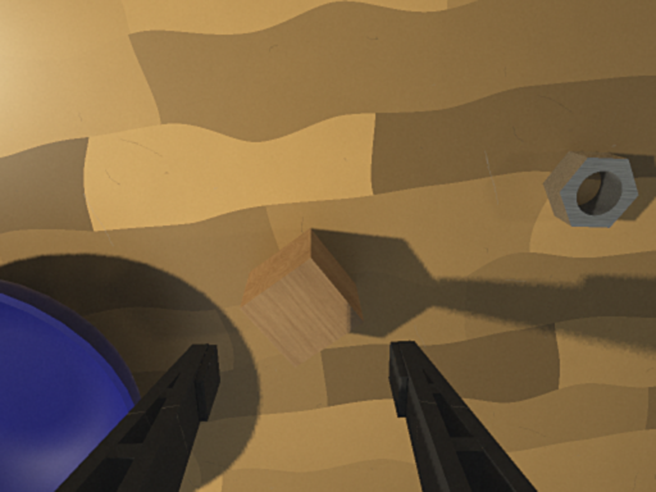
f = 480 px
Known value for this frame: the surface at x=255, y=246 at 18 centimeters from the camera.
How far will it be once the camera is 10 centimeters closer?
8 centimeters

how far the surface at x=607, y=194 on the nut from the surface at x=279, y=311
12.3 centimeters

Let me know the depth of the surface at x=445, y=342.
19.8 centimeters

